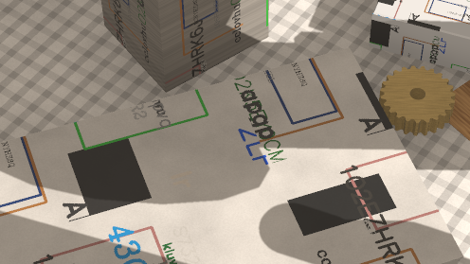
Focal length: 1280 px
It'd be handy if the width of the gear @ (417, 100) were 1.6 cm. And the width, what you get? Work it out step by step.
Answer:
Depth: about 71.1 cm
Endpoints: (380, 96), (453, 105)
Size in pixels = sqrt((453 - 380)^2 + (105 - 96)^2) = 74 px
Real size = depth * size in pixels / focal length = 71.1 * 74 / 1280 = 4.1 cm
